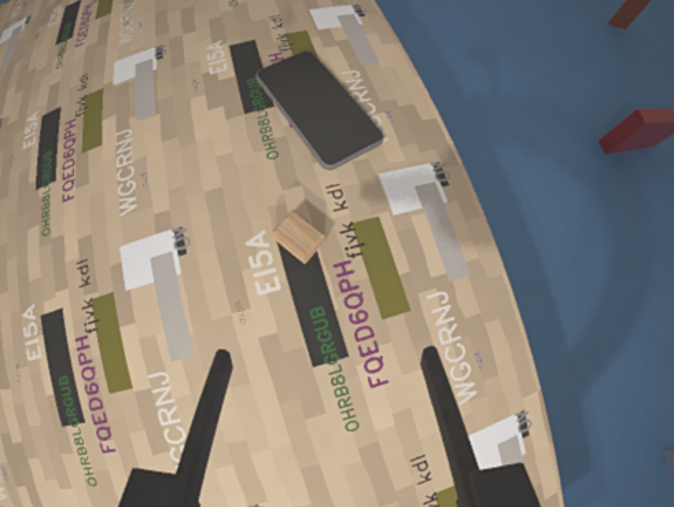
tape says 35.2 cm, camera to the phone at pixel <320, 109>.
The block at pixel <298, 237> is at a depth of 29.9 cm.
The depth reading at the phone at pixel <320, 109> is 35.2 cm.
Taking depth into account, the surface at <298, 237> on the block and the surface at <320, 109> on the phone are 14.1 cm apart.
